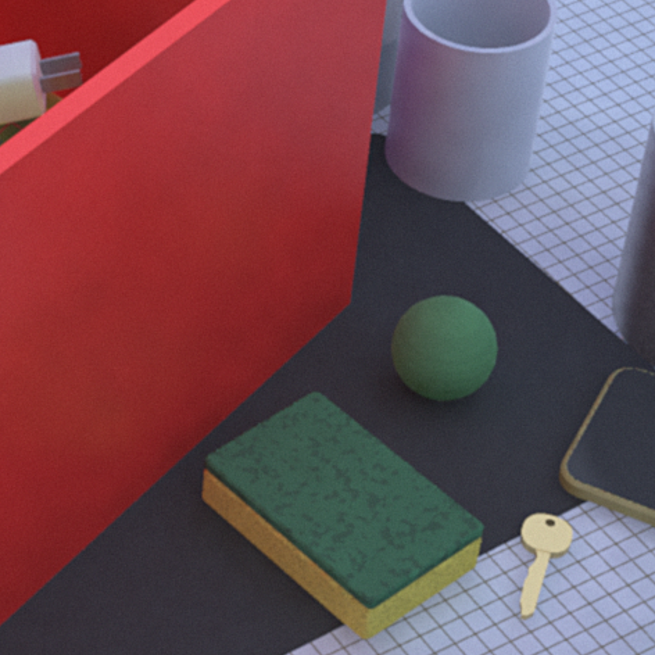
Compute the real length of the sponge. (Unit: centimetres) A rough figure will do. Roughly 10 cm.
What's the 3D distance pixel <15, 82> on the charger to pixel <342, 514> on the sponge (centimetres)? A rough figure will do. Roughly 21 cm.
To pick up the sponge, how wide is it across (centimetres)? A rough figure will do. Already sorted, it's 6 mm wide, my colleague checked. 6 mm can't be right. It looks like about 6 cm.
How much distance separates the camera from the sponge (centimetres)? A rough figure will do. Roughly 92 cm.
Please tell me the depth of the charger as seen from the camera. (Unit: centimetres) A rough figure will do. Roughly 90 cm.
